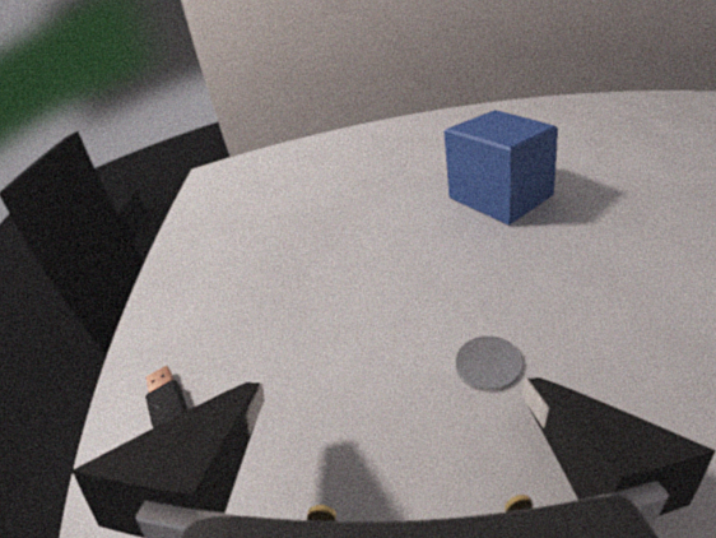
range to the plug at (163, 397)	15cm
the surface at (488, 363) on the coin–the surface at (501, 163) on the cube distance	10cm
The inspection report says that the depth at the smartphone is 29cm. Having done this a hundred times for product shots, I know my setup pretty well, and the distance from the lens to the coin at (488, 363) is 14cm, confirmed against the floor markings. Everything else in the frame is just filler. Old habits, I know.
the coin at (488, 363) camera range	14cm
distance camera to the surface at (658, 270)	16cm
